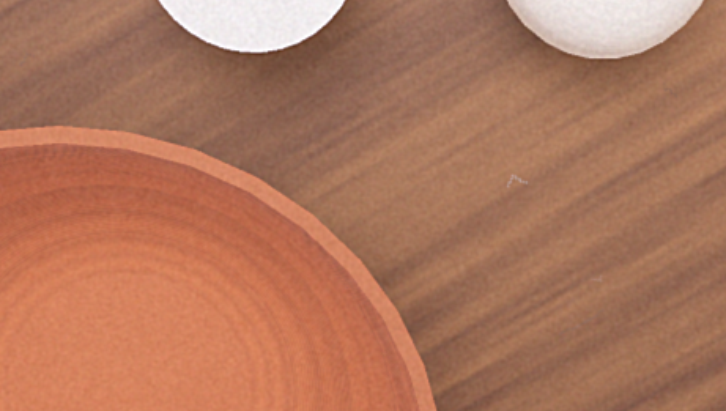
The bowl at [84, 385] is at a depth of 27.1 cm.
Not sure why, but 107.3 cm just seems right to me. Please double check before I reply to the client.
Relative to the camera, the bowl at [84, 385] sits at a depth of 27.1 cm.
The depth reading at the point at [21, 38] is 25.7 cm.
